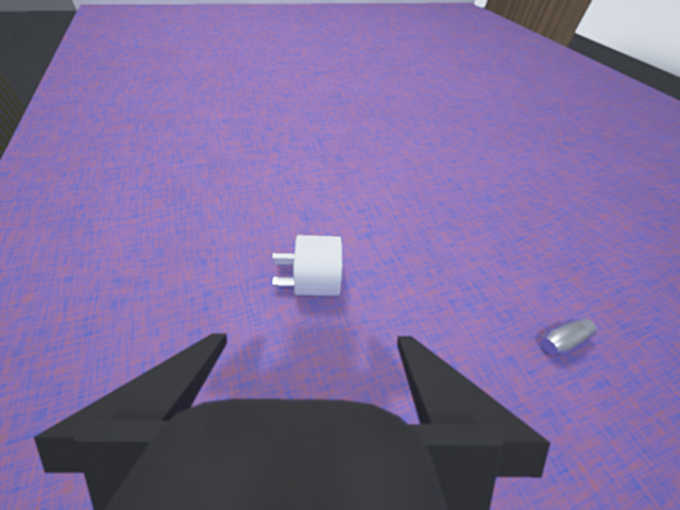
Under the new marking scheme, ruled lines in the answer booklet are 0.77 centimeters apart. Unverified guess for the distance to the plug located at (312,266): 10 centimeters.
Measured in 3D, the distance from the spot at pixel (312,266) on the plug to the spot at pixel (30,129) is 42.8 centimeters.
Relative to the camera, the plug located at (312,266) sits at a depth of 24 centimeters.
